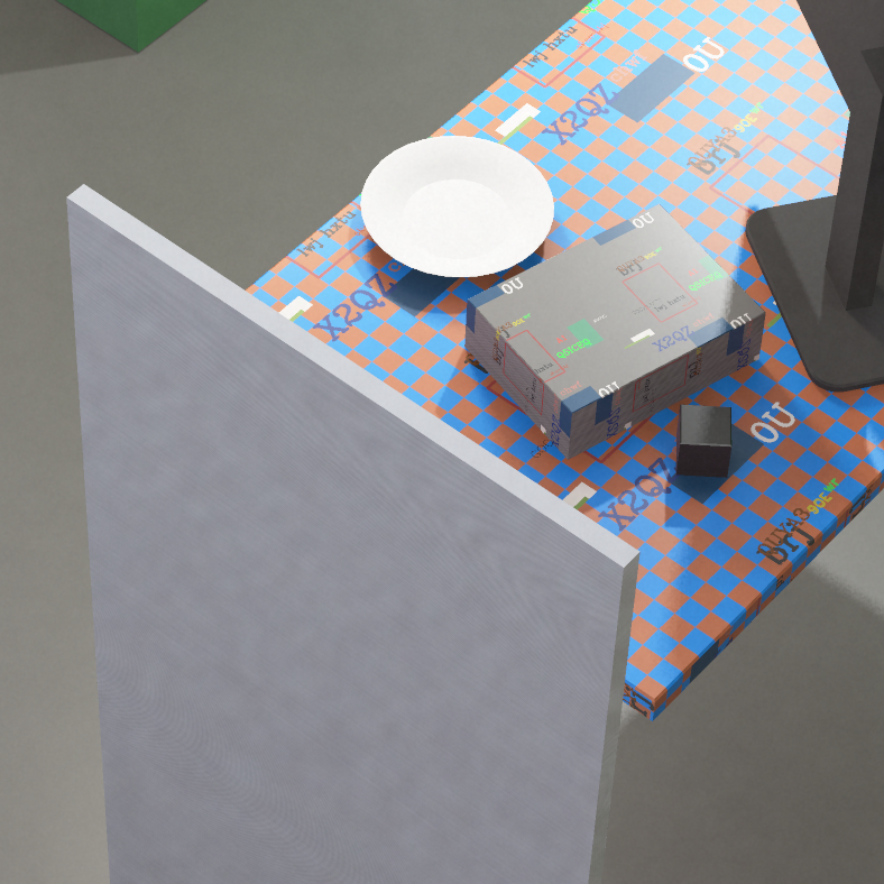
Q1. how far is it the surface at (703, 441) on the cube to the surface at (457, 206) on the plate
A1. about 0.37 meters

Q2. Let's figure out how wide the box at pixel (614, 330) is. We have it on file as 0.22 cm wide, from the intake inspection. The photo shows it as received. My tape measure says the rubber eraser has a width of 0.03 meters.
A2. That 0.22 cm doesn't fit this picture. I'd estimate 0.22 meters.

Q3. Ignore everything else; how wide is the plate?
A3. about 0.17 meters

